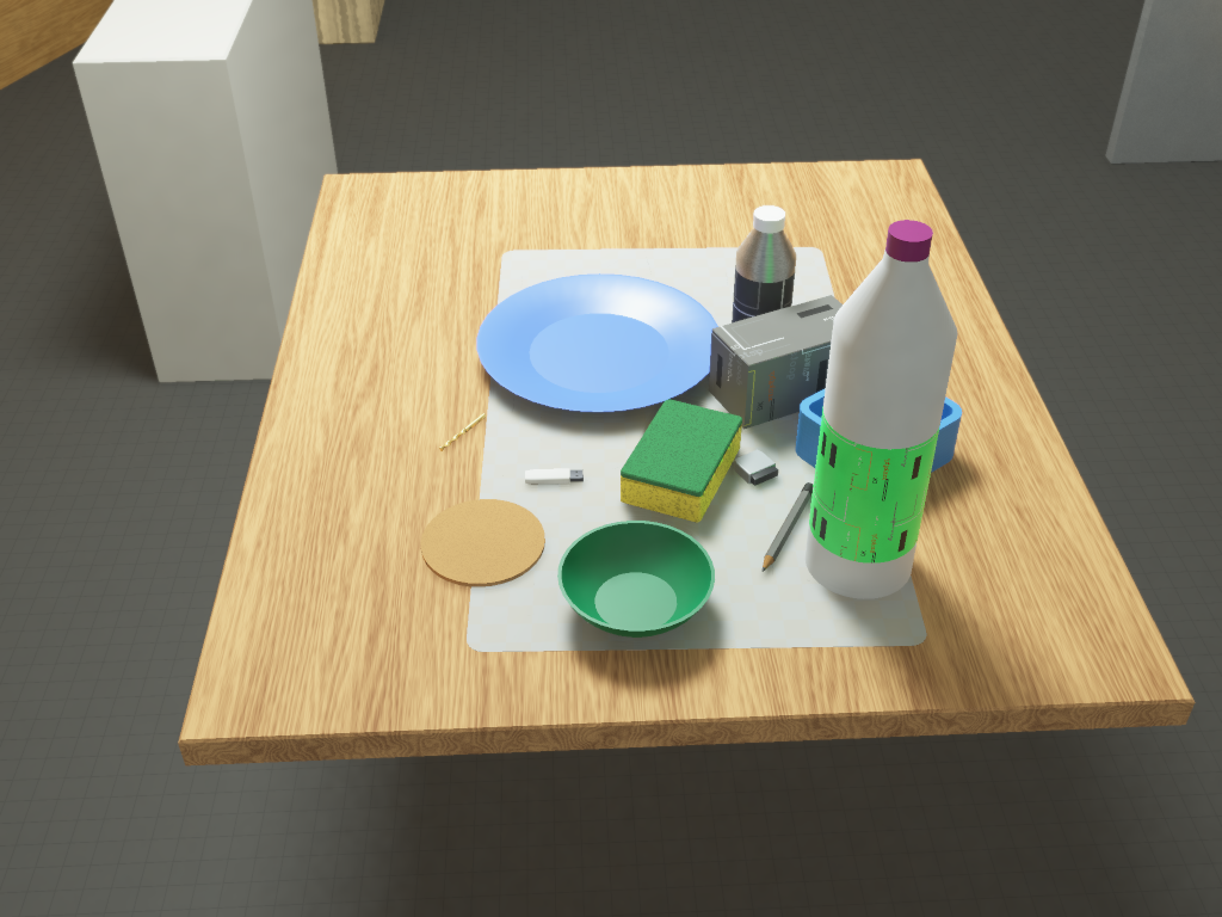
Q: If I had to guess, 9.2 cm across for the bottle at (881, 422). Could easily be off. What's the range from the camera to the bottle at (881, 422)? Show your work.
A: Actual span ≈ 8.5 cm
Opposite edges: (823, 401), (941, 416)
Span in the image = √((941 - 823)² + (416 - 401)²) = 119 px
Focal length ≈ 1320 px
Depth = focal length · actual span / span in the image = 1320 · 8.5 / 119 = 94.3 cm
